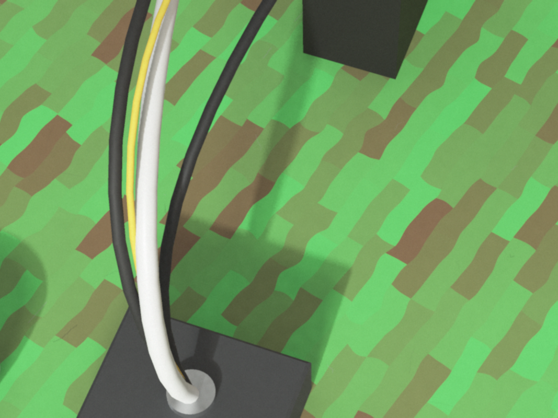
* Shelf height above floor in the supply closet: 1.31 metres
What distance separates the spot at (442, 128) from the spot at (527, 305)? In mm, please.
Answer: 134 mm
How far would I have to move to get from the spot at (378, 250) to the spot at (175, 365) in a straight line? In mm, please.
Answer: 193 mm
